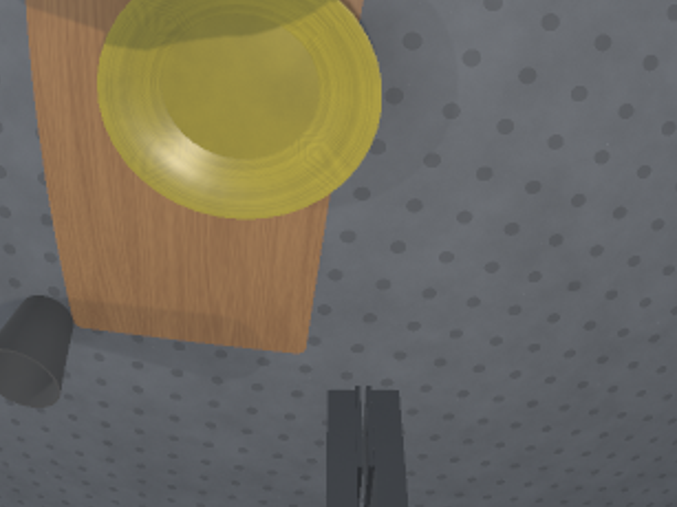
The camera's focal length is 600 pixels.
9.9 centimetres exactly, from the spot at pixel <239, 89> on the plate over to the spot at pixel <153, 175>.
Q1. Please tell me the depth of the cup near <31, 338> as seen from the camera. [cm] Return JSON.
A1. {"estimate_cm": 52.5}

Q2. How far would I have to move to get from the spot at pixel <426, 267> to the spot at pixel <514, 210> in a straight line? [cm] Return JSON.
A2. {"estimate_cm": 9.8}

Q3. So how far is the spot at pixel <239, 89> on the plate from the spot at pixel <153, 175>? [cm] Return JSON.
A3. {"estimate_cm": 9.9}

